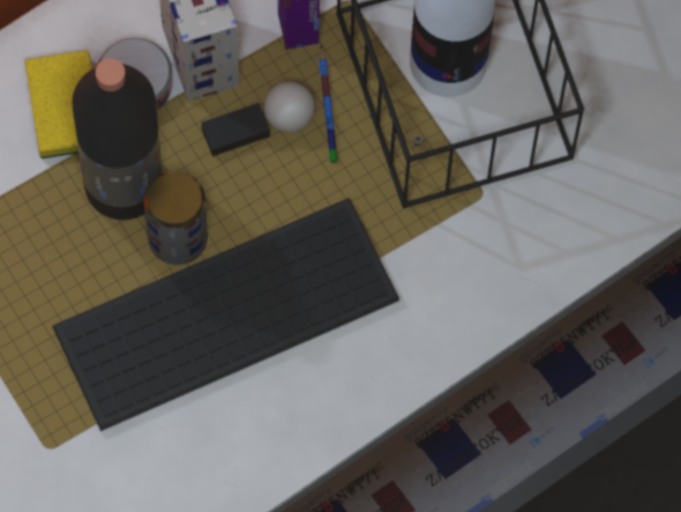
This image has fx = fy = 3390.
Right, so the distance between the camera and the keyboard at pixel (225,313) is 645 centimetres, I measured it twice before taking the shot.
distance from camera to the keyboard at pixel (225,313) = 645 centimetres
